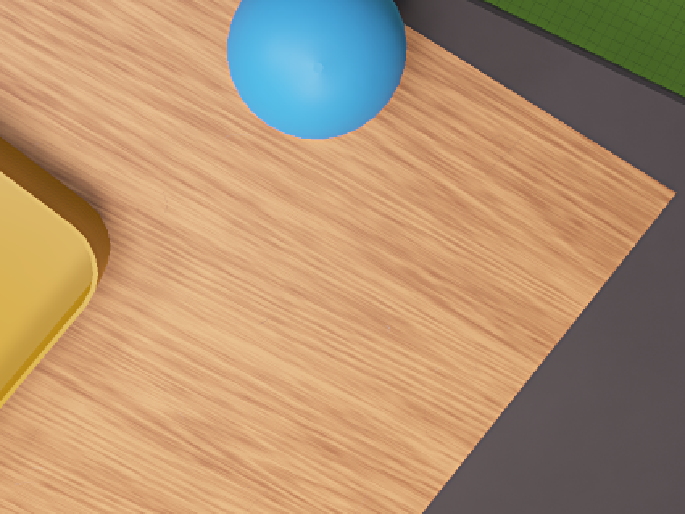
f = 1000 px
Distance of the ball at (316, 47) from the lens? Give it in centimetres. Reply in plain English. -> Estimated at 36.4 cm.
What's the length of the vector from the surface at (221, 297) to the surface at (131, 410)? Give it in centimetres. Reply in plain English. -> I'd say 7.9 cm.
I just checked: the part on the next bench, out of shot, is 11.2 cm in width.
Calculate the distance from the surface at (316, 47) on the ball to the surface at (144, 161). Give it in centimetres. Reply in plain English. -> 12.4 cm or so.
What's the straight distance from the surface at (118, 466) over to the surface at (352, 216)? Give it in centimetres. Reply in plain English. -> Around 18.1 cm, point to point.
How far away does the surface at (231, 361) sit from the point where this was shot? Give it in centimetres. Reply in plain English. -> Depth: 49.1 cm.
